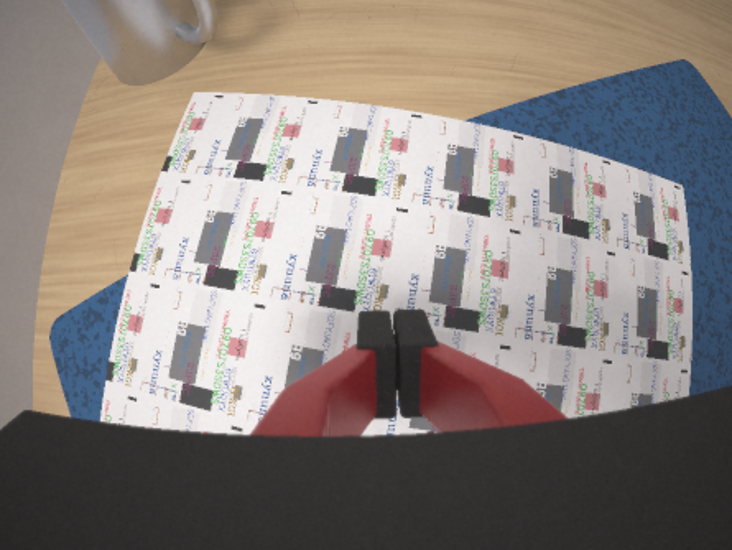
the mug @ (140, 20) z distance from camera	0.16 m
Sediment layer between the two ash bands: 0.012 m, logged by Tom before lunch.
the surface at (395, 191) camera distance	0.19 m
